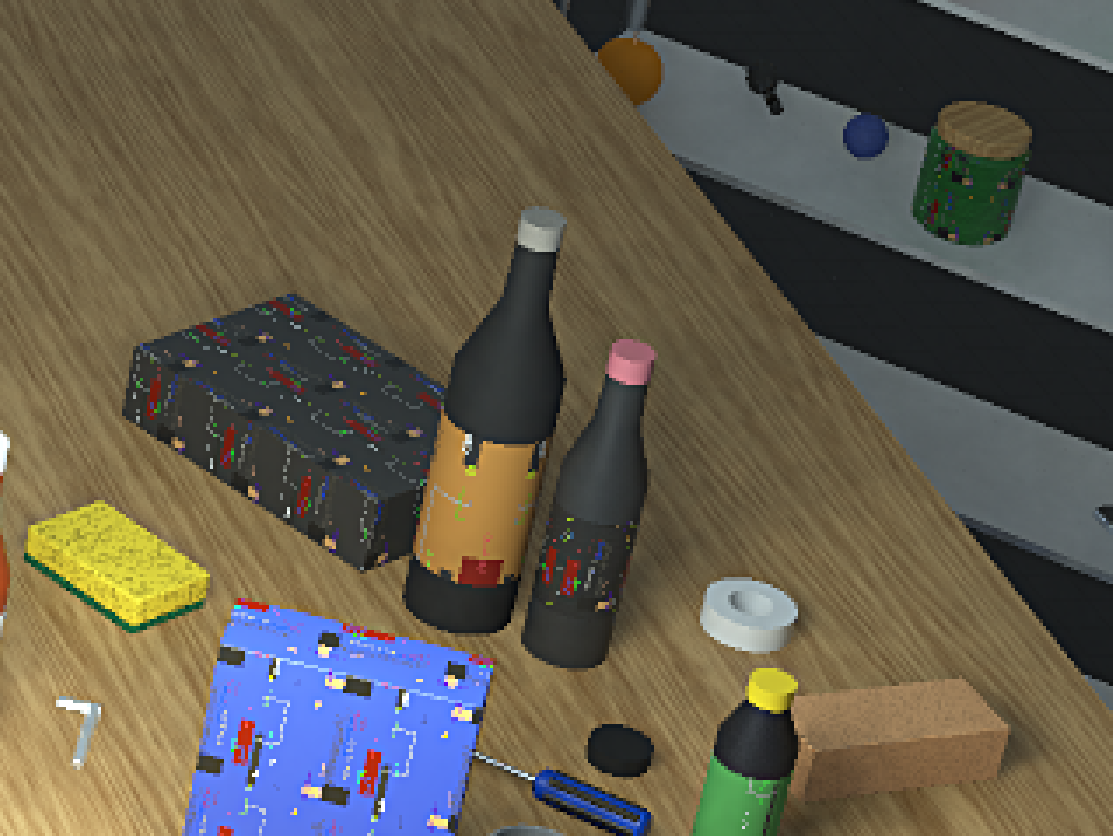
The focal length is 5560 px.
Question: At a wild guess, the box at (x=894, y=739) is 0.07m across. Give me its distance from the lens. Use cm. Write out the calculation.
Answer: True span ≈ 7.0 cm
Edges: (892, 688), (904, 789)
Span in the image = sqrt((904 - 892)^2 + (789 - 688)^2) = 102 px
Depth = focal length * true span / span in the image = 5560 * 7.0 / 102 = 381.6 cm
